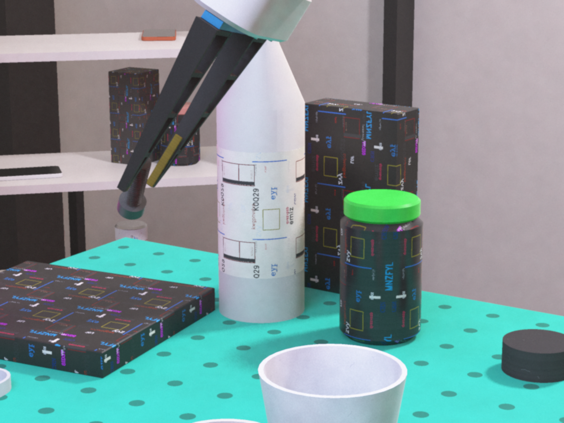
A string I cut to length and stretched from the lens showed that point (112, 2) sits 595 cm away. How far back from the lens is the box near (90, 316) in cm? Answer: approx. 151 cm
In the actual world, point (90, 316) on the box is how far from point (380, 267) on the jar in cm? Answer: approx. 34 cm
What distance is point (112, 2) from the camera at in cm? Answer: 595 cm
